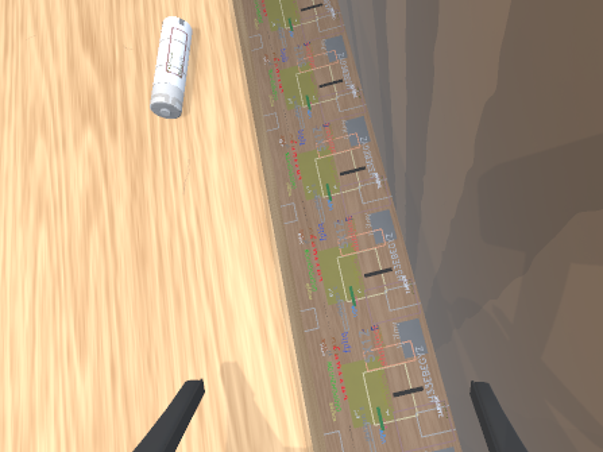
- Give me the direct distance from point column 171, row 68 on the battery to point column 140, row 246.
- approximately 8.7 cm
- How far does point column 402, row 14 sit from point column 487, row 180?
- approximately 20.7 cm
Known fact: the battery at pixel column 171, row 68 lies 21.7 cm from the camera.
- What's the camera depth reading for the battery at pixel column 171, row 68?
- 21.7 cm
